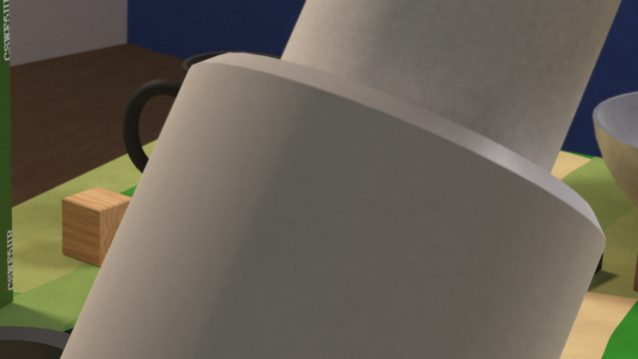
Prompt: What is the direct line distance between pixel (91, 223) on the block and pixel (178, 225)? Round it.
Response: around 69 cm

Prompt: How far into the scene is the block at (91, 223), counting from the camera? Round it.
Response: around 89 cm

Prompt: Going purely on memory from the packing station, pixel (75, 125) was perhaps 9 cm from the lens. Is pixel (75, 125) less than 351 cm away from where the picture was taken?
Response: no

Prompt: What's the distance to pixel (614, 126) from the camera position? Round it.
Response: around 104 cm

